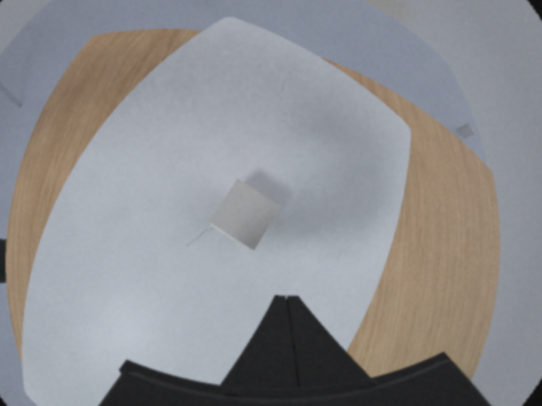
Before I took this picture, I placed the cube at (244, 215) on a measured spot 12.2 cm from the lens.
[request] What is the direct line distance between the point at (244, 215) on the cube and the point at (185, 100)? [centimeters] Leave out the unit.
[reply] 12.2
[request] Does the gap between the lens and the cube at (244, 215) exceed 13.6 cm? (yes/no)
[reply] no
